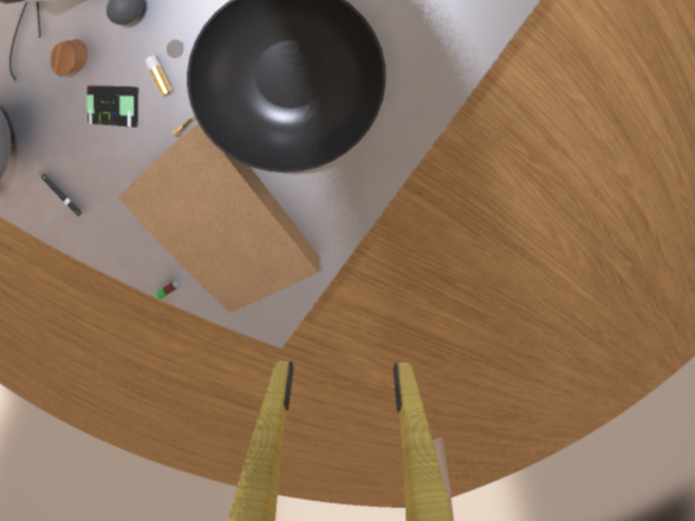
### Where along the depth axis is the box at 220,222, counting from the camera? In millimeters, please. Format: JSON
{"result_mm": 390}

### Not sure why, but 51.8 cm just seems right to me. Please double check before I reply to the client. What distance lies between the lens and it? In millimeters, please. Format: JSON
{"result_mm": 390}

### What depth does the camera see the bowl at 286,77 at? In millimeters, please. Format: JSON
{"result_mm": 317}

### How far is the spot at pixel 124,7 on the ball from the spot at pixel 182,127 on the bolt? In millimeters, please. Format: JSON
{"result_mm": 164}

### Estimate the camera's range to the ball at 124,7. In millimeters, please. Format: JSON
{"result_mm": 219}

